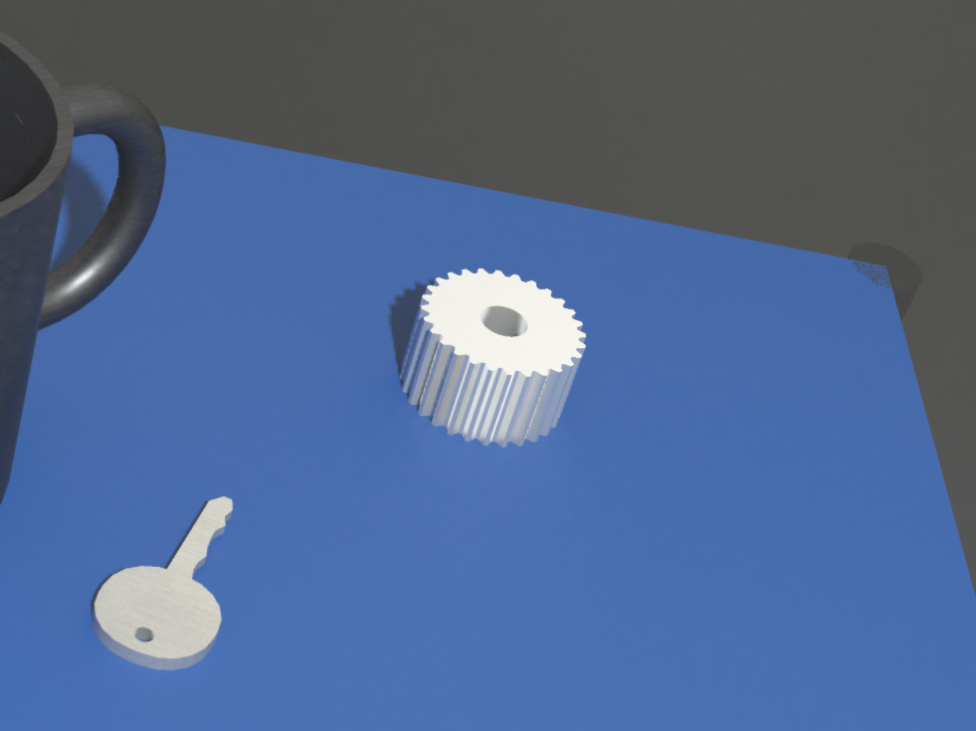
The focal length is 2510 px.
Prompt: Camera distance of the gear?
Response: 550 mm.

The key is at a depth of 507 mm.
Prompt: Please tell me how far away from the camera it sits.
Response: 507 mm.

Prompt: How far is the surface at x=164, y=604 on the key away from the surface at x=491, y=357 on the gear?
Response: 104 mm.

